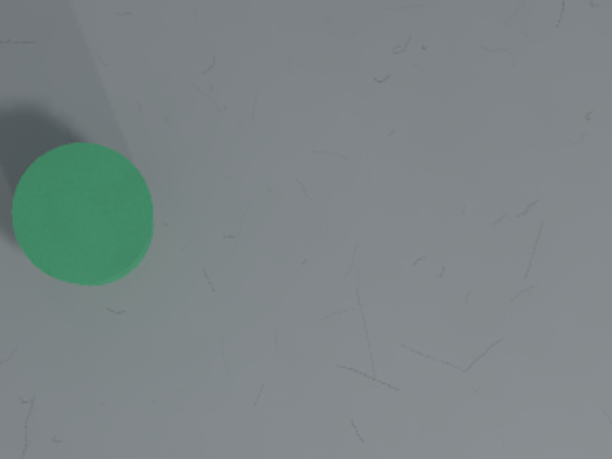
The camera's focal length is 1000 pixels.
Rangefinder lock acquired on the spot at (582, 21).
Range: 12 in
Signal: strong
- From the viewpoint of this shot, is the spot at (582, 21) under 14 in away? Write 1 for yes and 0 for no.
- 1
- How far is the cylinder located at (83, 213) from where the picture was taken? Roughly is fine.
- 10 in
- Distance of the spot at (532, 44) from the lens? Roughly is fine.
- 12 in
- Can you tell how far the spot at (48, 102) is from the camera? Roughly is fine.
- 11 in
